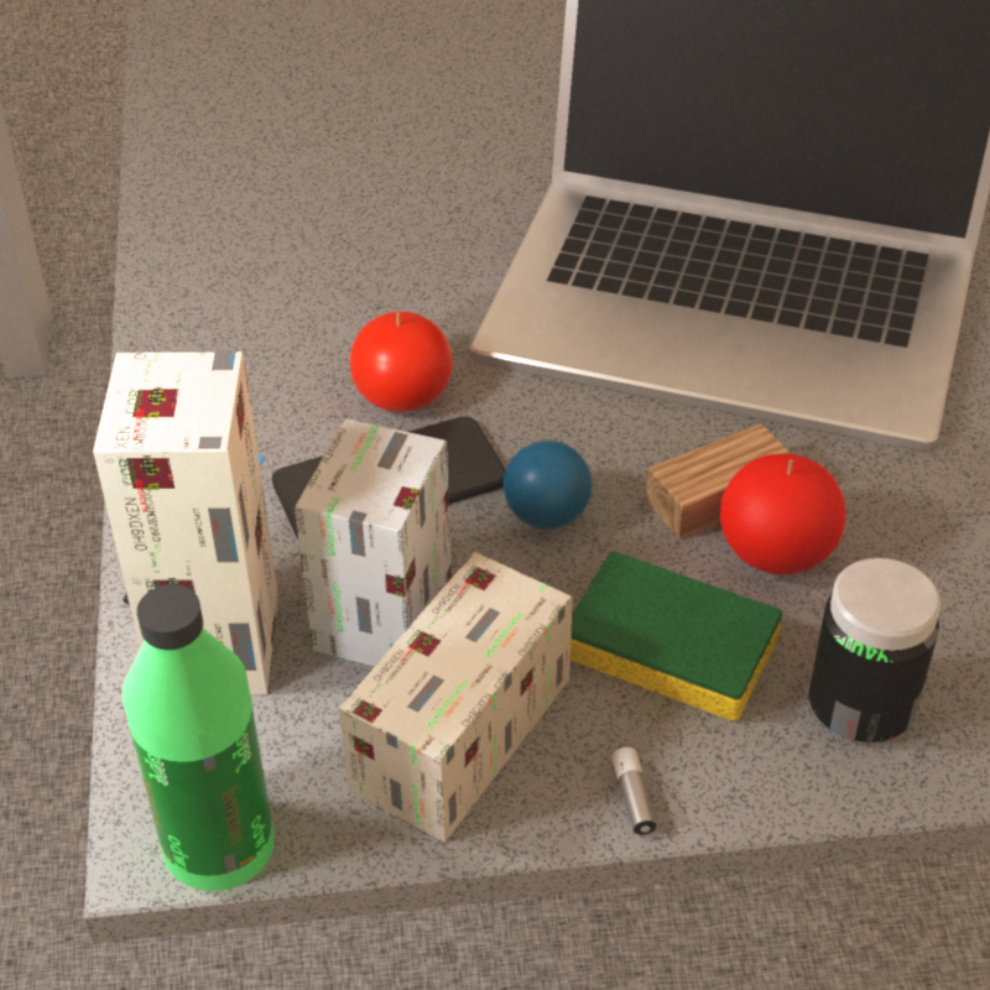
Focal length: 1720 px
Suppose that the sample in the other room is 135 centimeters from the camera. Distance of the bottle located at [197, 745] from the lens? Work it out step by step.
Physical size: about 6.0 cm
Endpoints: (135, 749), (255, 725)
Size in the image = sqrt((255 - 135)^2 + (749 - 725)^2) = 122 px
Depth = focal length * physical size / size in the image = 1720 * 6.0 / 122 = 84.6 cm
